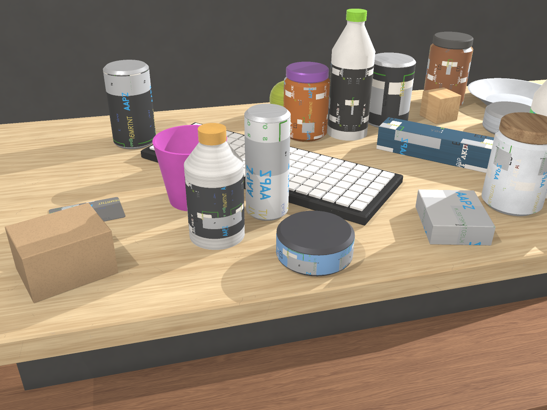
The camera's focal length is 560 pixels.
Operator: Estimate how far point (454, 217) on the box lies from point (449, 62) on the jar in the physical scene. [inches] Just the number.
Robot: 17
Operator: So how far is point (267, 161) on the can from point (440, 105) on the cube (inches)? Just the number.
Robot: 17
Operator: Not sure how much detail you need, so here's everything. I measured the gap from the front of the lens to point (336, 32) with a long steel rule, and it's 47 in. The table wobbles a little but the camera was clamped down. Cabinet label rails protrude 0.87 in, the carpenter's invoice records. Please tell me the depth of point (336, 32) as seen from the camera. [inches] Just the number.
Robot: 47
